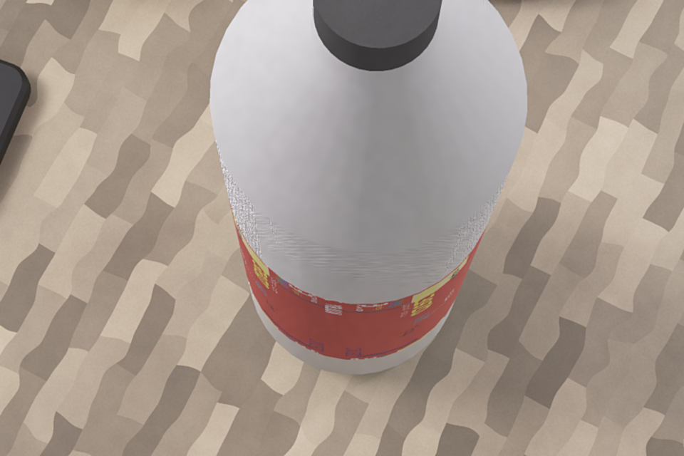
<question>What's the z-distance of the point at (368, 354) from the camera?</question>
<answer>59.9 centimetres</answer>
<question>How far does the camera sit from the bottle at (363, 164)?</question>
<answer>39.9 centimetres</answer>
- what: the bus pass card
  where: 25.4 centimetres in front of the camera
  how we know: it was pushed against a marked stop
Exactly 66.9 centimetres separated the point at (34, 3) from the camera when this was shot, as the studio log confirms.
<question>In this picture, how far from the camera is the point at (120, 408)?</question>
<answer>62.9 centimetres</answer>
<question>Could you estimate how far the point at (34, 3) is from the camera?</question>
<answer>66.9 centimetres</answer>
